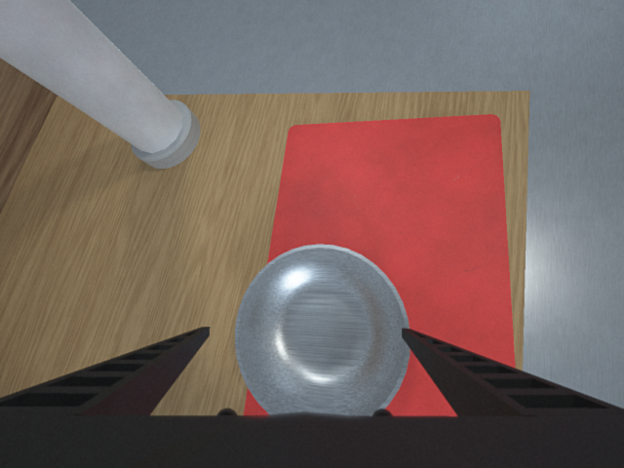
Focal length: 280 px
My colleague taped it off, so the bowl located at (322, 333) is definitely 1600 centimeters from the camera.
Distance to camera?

Roughly 25.1 centimeters. The 1600 centimeters figure must have the wrong number or unit.

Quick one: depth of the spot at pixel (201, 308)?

29.2 centimeters

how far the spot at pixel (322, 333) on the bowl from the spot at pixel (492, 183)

20.8 centimeters

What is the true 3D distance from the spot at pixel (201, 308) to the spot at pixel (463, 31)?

134.8 centimeters

